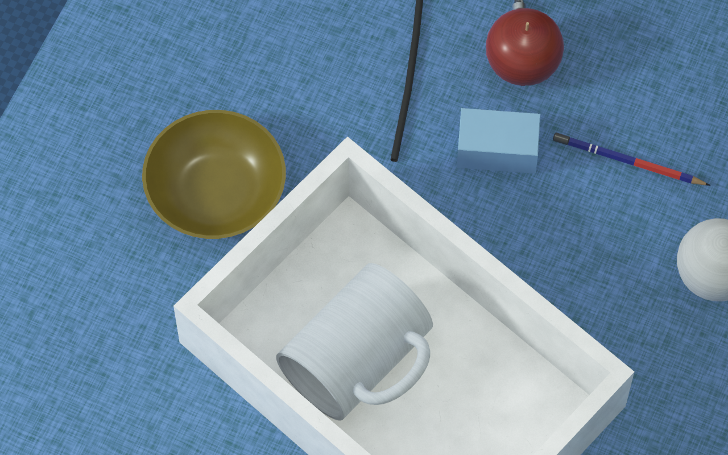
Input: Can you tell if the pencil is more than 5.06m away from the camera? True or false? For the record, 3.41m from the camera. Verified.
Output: False
